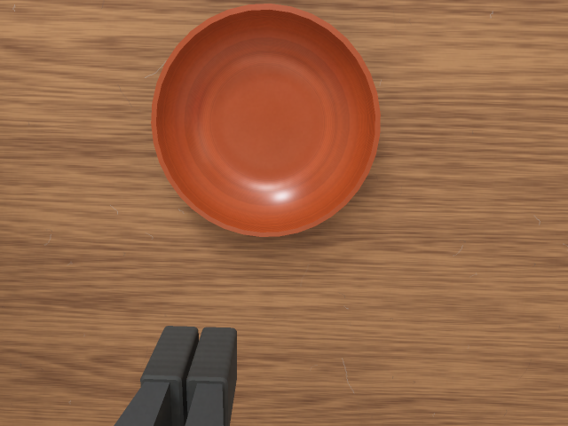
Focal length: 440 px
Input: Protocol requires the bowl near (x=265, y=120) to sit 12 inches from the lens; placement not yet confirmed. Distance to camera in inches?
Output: ~11.1 inches
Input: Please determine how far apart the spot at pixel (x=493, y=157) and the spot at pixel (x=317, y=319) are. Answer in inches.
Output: ~6.5 inches
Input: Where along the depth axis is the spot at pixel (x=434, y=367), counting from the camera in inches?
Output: ~13.3 inches
